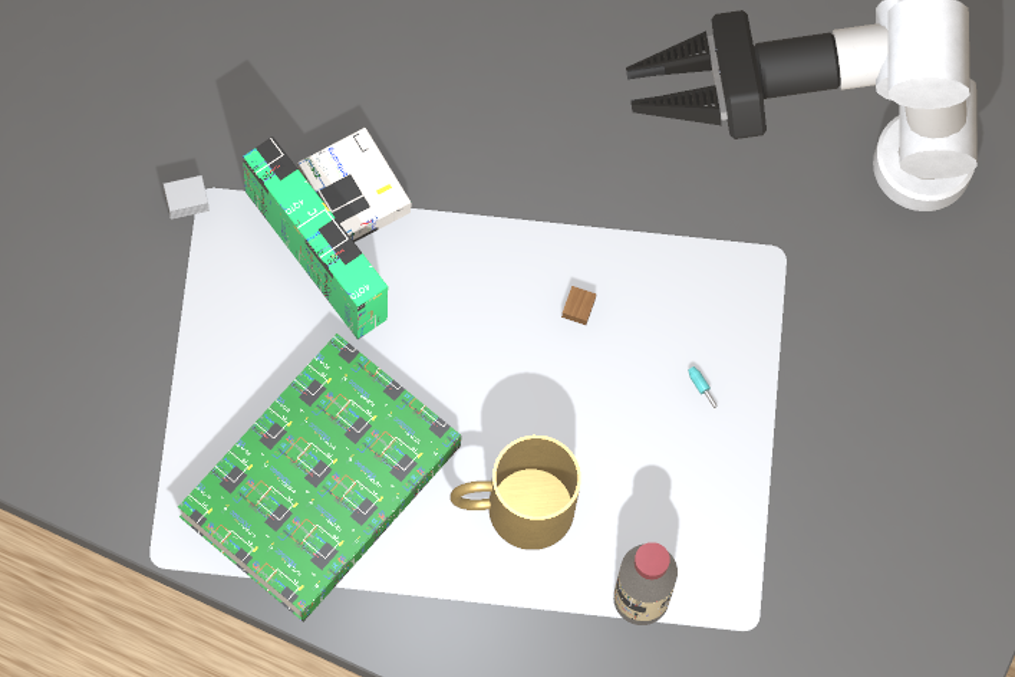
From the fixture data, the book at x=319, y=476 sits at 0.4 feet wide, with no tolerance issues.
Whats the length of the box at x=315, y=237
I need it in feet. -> 0.5 feet
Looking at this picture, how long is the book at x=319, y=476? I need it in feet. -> 0.6 feet
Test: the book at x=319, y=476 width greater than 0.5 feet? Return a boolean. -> False
